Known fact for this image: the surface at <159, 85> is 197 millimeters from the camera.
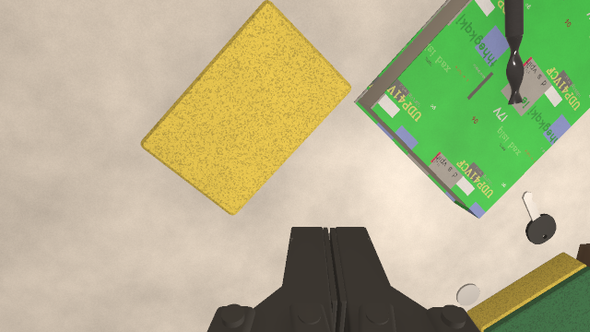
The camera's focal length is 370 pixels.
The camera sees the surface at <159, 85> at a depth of 197 millimeters.
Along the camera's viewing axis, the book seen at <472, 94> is 201 millimeters out.
